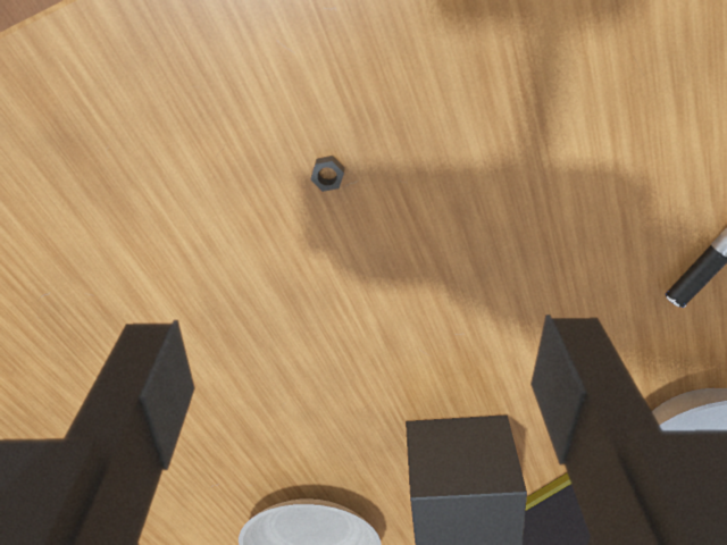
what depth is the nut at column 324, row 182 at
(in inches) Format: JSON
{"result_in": 9.5}
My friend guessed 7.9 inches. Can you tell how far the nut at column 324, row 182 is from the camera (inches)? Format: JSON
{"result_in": 9.5}
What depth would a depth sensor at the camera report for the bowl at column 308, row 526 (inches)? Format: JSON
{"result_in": 15.3}
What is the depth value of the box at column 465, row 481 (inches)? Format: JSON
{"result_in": 11.5}
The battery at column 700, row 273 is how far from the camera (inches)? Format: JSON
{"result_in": 10.2}
